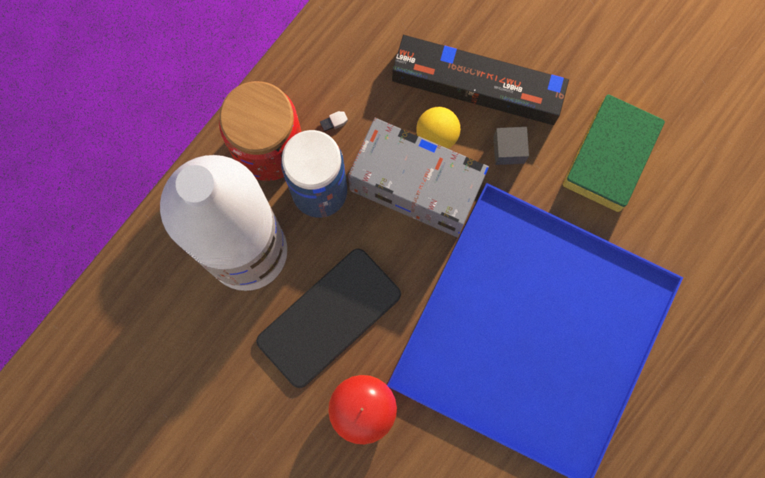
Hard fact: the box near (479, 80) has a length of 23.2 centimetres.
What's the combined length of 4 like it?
92.8 centimetres
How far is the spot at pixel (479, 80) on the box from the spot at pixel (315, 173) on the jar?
29.7 centimetres
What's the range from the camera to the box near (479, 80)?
134.5 centimetres
